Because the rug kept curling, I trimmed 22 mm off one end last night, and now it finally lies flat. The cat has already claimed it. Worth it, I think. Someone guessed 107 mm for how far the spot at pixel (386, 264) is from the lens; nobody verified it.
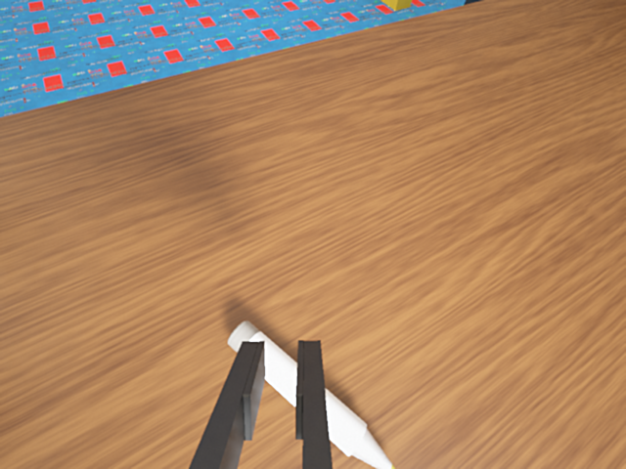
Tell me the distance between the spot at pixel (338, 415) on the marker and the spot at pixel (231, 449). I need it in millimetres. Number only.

109

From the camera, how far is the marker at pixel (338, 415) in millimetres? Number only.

162

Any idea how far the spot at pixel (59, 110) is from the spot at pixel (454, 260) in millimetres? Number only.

423

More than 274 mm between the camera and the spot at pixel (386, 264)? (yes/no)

No.

